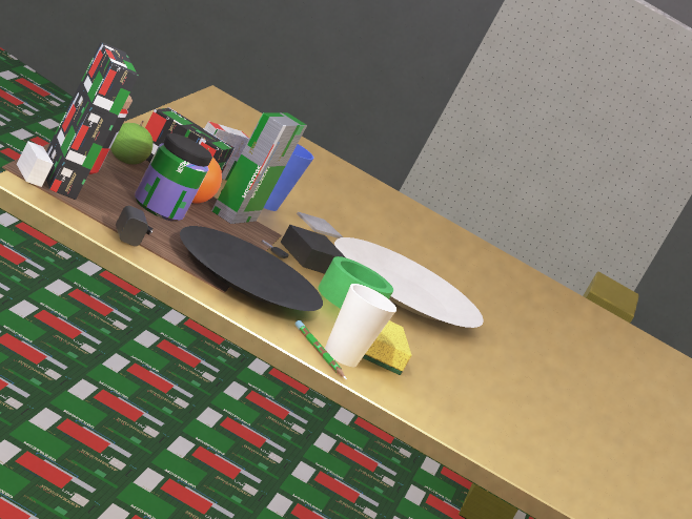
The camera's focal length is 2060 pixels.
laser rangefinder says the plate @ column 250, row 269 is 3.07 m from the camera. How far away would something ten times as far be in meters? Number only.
30.7
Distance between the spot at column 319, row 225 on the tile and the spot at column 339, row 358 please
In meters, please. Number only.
0.63
